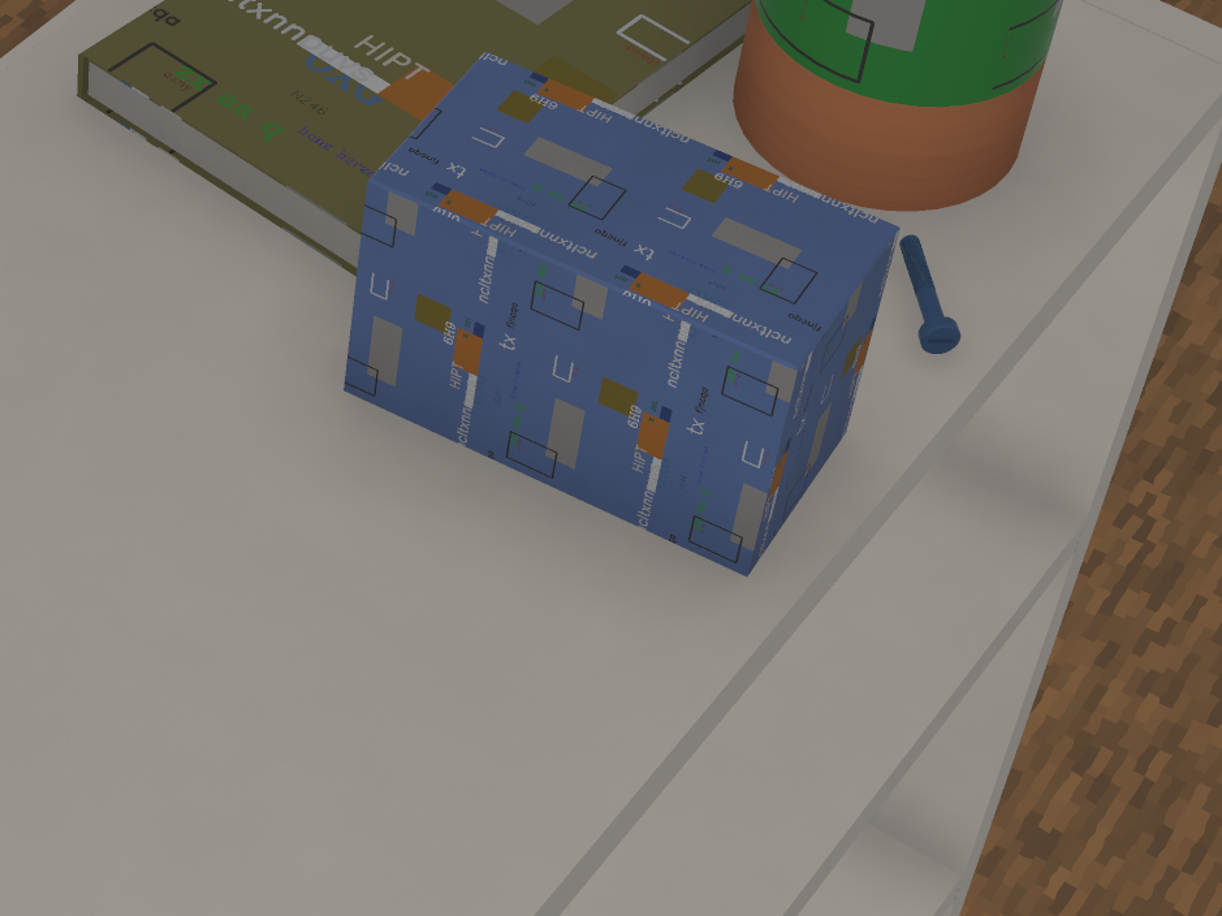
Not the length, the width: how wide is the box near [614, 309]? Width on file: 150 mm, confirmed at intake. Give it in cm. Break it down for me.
True span ≈ 15.0 cm (given)
So the width is 15.0 cm.
